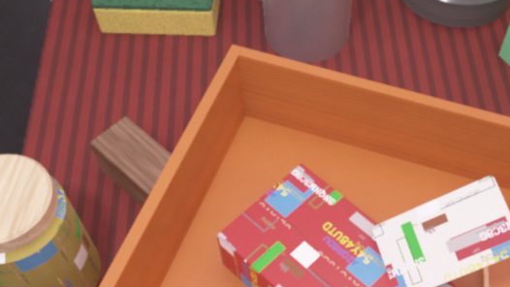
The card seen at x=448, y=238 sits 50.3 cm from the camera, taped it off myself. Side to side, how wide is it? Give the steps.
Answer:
Depth = 50.3 cm (your figure)
Edges: (432, 200), (462, 275)
Apparent size = √((462 − 432)² + (275 − 200)²) = 81 px
Focal length ≈ 670 px
Physical size = depth × apparent size / focal length = 50.3 × 81 / 670 = 6.1 cm
